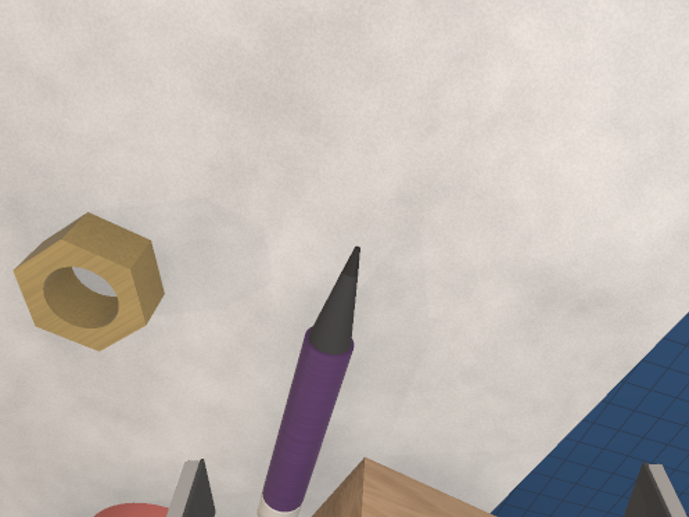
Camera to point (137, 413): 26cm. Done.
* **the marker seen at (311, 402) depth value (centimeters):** 23
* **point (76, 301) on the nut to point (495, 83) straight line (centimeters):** 16
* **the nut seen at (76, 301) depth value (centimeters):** 22
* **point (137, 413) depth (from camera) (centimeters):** 26
